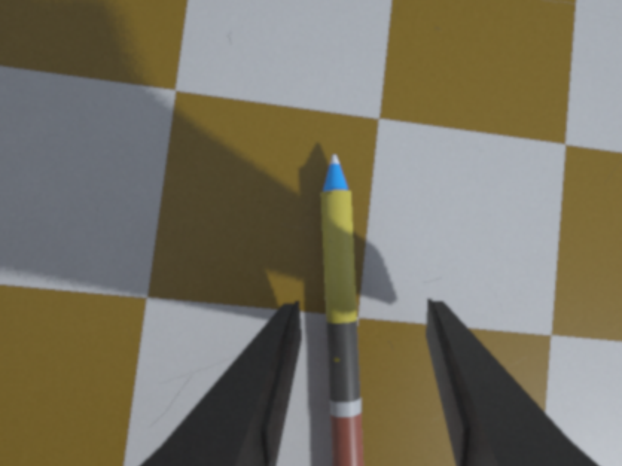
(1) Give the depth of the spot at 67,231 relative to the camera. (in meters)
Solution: Its depth is about 0.111 m.
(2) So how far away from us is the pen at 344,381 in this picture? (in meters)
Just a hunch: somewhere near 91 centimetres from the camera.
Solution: Looks like 0.101 m.
